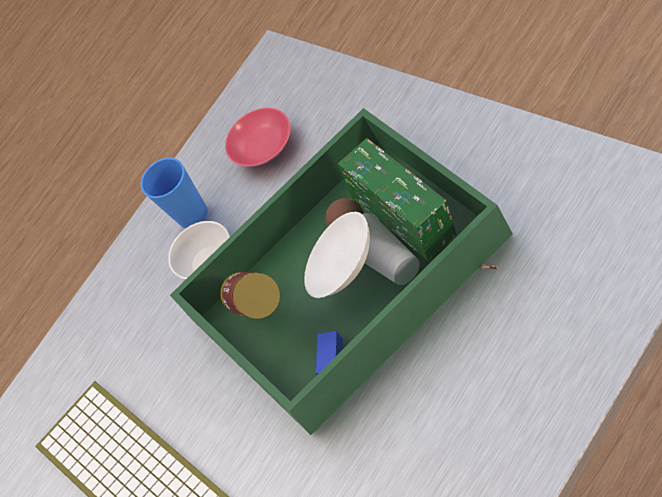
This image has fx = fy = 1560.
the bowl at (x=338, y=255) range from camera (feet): 7.3
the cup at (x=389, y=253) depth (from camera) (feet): 7.2
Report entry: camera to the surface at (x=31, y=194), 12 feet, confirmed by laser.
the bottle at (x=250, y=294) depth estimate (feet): 7.1
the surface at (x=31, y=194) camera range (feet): 12
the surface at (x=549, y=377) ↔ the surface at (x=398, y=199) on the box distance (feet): 1.1
